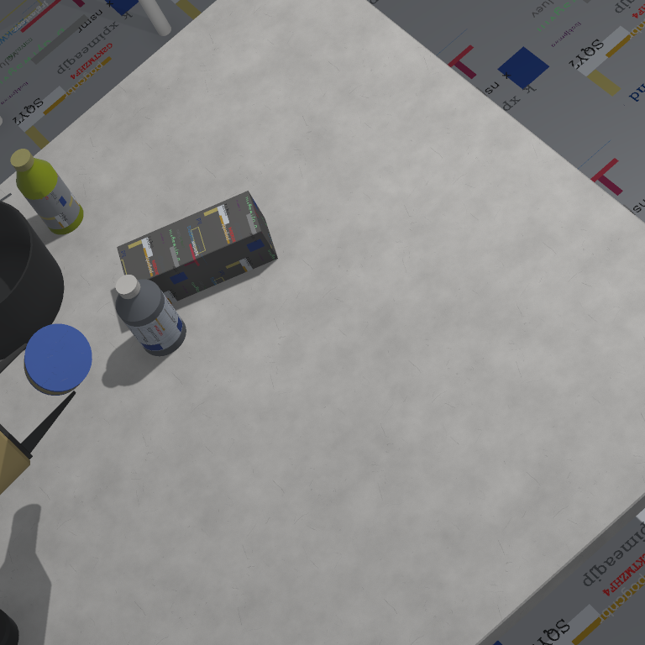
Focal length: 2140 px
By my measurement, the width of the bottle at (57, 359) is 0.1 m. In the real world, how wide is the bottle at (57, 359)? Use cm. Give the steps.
Actual size ≈ 10.0 cm (from the question)
So the width is 10.0 cm.
